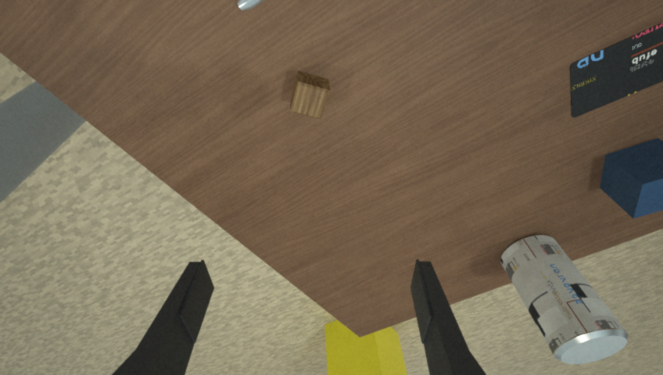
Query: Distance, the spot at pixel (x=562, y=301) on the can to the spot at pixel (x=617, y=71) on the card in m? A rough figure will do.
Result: It comes to 0.21 m.
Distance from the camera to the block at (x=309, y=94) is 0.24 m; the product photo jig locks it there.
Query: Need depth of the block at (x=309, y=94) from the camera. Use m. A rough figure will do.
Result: No need to estimate: it's 0.24 m.
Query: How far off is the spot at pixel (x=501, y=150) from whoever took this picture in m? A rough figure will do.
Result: It's 0.31 m away.
